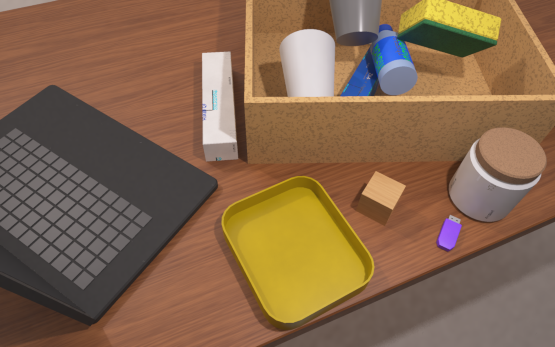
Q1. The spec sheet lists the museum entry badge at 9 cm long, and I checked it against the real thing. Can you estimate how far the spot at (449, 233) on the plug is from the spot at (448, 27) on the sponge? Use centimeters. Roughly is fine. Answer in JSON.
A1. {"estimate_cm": 26}

